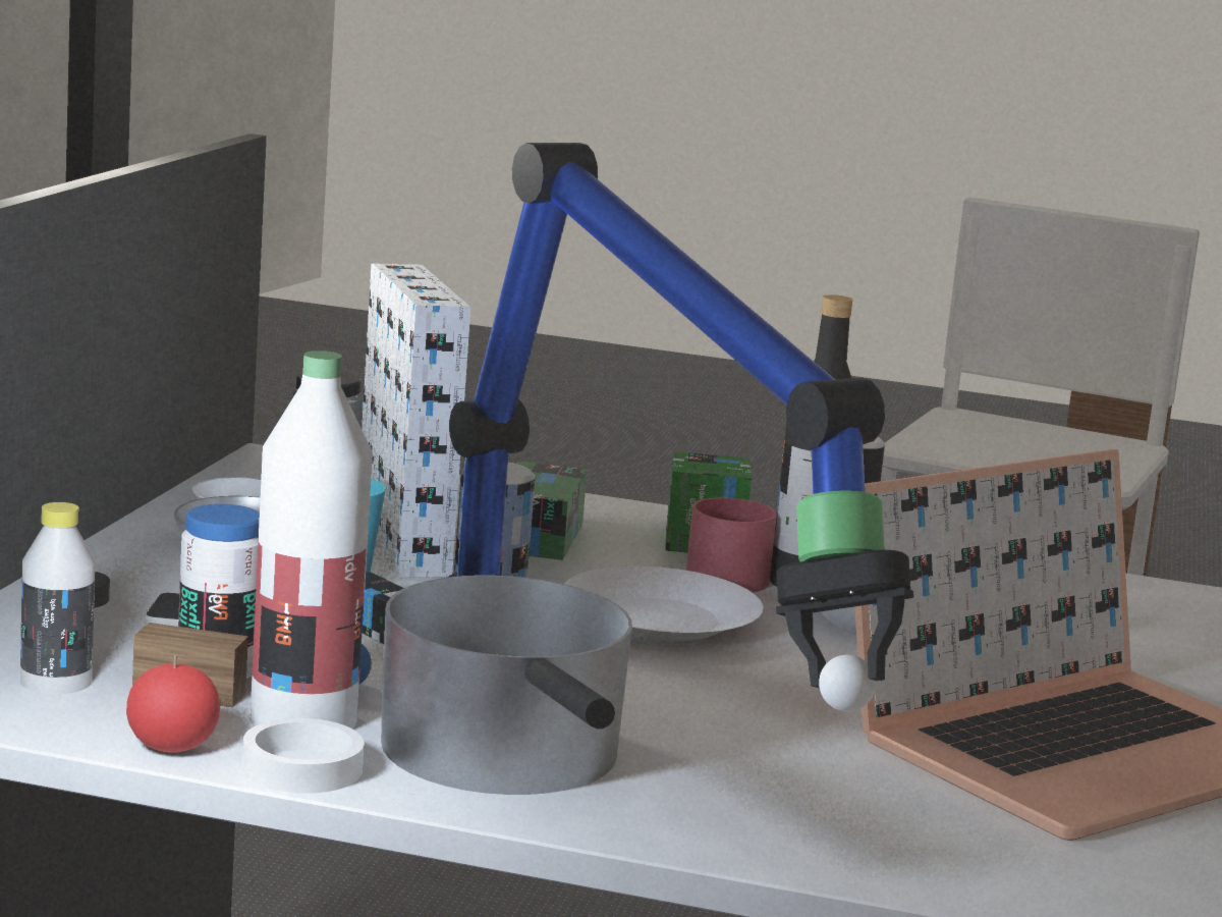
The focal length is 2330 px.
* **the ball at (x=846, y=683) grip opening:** 0.04 meters
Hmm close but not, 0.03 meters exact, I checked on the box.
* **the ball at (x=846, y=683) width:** 0.03 meters
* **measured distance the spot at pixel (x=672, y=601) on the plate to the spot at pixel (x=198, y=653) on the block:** 0.43 meters
